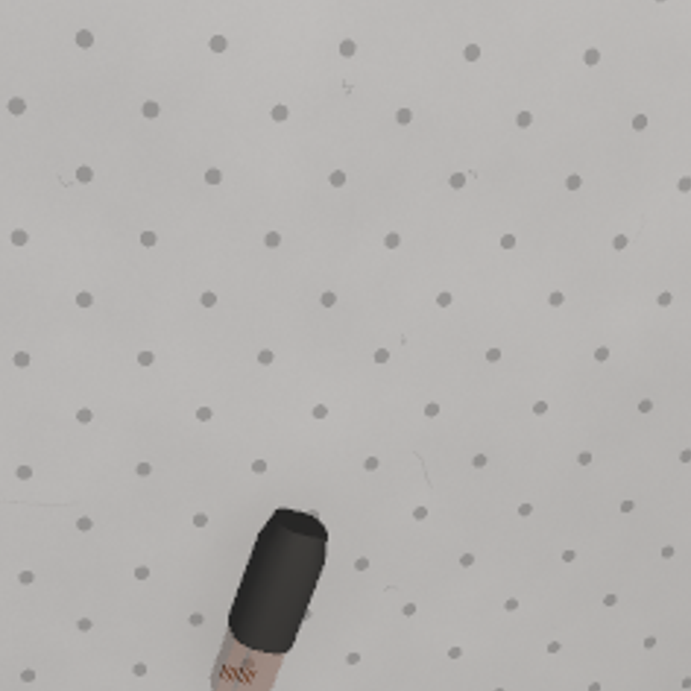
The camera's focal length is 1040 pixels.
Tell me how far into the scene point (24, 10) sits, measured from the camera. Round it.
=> Approximately 17 centimetres.
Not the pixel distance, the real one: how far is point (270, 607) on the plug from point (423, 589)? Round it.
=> Approximately 4 centimetres.
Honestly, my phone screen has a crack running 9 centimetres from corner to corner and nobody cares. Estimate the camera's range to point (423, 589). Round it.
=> Approximately 23 centimetres.
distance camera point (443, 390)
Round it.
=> Approximately 22 centimetres.
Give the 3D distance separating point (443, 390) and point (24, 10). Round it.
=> Approximately 11 centimetres.
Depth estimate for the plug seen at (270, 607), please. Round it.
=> Approximately 21 centimetres.
